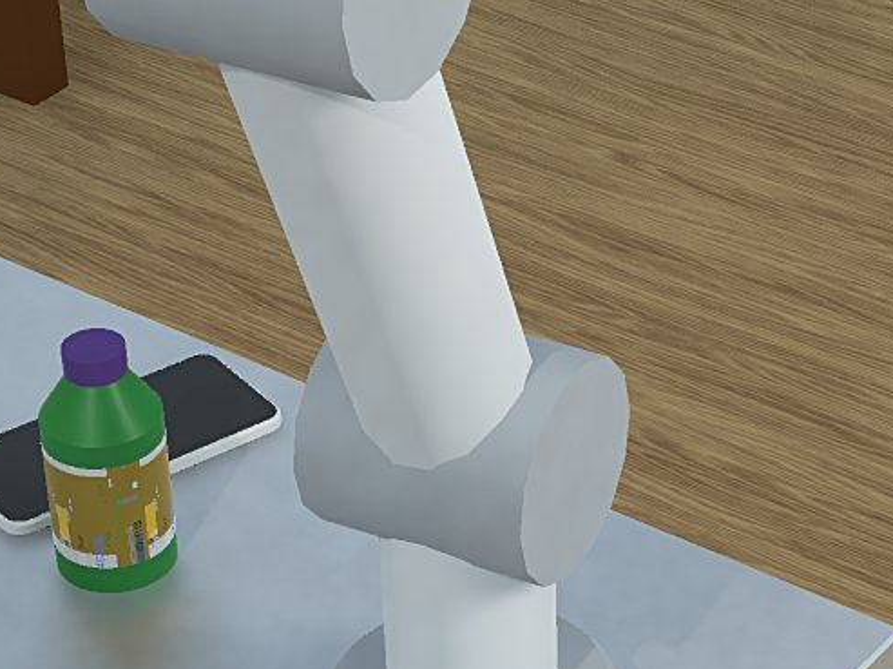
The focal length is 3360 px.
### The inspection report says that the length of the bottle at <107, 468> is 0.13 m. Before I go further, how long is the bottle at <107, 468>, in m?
0.13 m

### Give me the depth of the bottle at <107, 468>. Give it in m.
around 1.56 m

